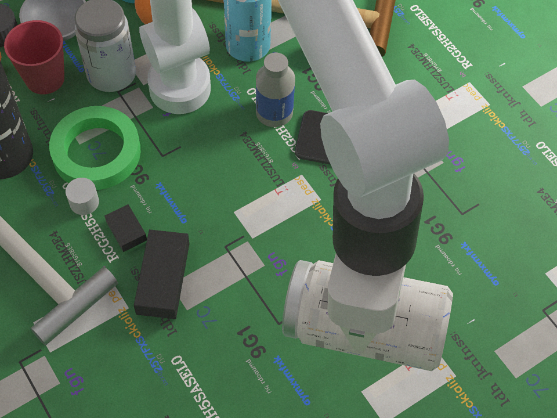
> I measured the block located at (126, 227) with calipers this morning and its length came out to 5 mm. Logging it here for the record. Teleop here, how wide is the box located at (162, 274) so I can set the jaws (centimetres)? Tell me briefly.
5 cm
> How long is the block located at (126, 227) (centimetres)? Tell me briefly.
I think there's been a mix-up: it looks like 5 cm, not 5 mm.
